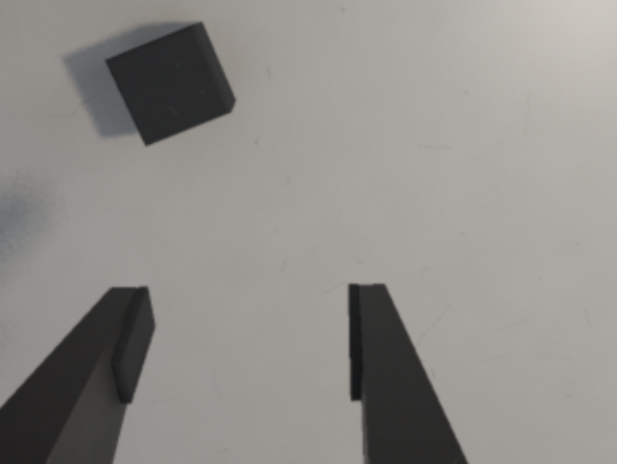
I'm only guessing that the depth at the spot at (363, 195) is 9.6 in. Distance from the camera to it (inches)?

11 in

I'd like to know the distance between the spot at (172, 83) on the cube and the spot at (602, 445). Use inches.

9.6 in

